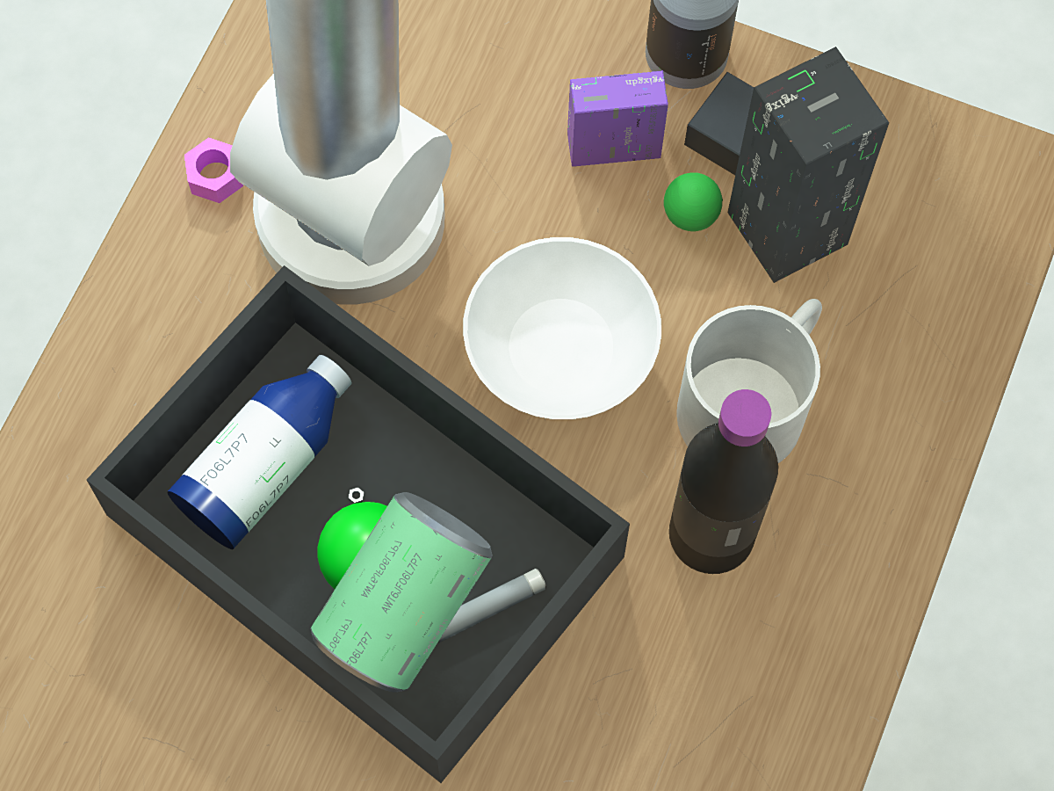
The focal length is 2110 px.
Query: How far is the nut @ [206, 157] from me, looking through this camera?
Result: 1.56 m
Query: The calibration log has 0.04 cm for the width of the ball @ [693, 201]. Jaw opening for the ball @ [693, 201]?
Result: Roughly 0.04 m. The 0.04 cm figure must have the wrong number or unit.
